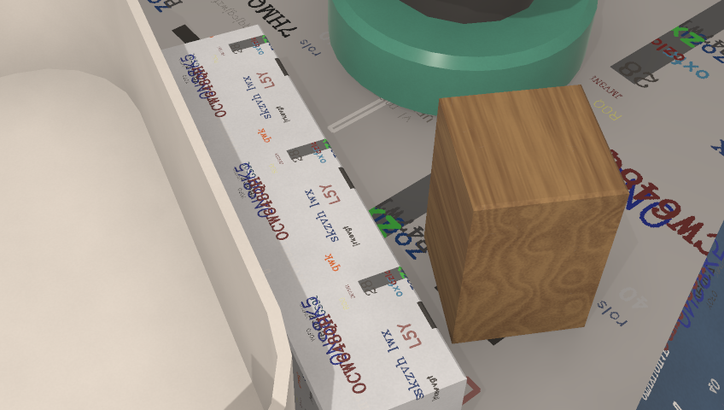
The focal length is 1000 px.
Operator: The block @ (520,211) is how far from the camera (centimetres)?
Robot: That's 30.5 cm.
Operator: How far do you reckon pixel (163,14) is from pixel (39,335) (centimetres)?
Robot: It's about 18.4 cm.
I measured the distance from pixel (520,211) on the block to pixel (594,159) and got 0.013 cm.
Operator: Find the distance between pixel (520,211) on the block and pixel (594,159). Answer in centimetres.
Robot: 0.013 cm can't be right. It looks like about 3.1 cm.
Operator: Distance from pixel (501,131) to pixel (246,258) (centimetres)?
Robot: Somewhere around 9.5 cm.
